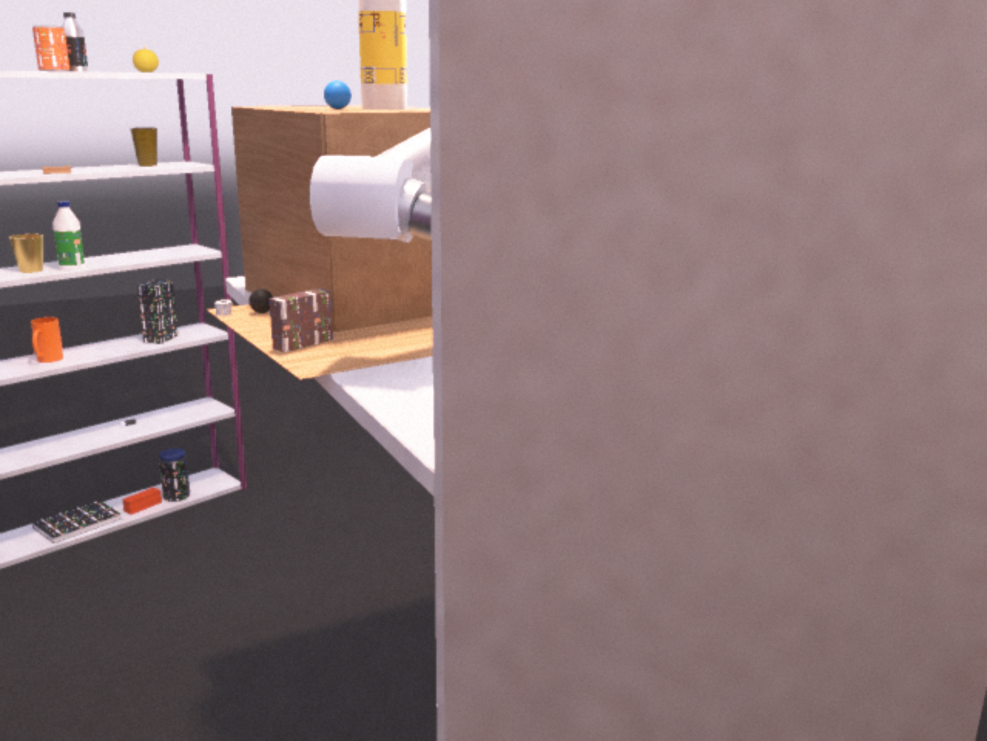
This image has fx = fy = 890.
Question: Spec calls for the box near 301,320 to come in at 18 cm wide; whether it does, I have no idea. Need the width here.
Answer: 9 cm.

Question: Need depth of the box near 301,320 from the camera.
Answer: 126 cm.

